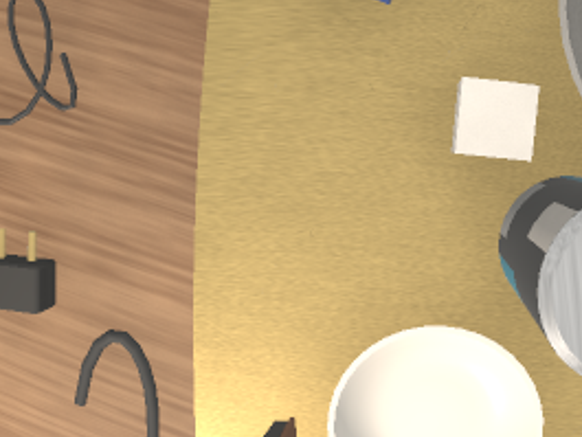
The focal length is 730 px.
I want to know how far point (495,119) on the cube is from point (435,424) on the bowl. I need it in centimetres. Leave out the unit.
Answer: 15.2
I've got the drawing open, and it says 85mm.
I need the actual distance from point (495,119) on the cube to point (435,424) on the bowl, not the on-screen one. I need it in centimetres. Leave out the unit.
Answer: 8.5
